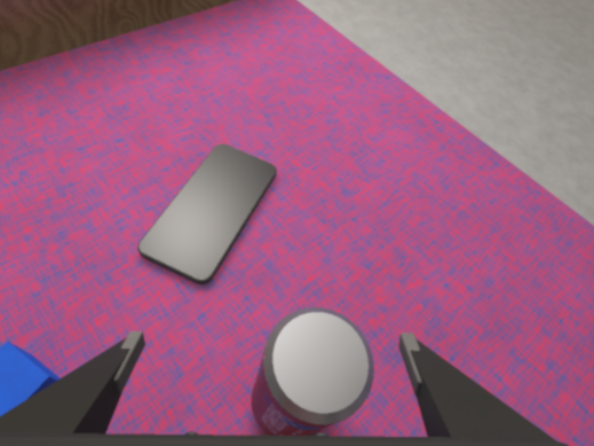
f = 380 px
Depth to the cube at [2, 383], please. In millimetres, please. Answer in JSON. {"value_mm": 235}
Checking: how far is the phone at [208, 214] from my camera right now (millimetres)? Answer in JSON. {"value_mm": 357}
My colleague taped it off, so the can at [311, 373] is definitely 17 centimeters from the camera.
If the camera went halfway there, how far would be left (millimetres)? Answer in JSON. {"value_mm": 85}
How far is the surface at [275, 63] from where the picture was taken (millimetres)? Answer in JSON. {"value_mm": 494}
